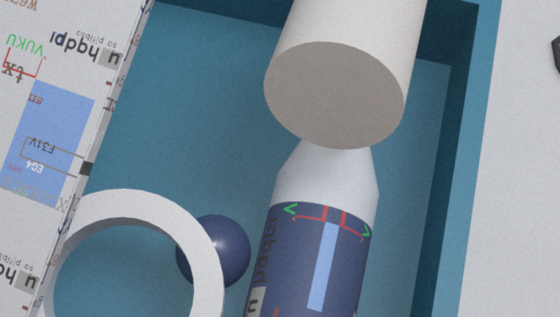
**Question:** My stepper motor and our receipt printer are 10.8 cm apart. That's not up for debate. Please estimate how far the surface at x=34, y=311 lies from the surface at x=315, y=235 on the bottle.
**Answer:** A string stretched from the surface at x=315, y=235 on the bottle to the surface at x=34, y=311 would measure 14.7 cm.

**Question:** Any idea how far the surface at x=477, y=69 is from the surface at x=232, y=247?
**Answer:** Going straight from the surface at x=477, y=69 to the surface at x=232, y=247 covers 17 cm.

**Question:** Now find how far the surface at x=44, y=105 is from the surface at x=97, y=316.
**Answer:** Between the surface at x=97, y=316 and the surface at x=44, y=105, the distance is 13.3 cm.

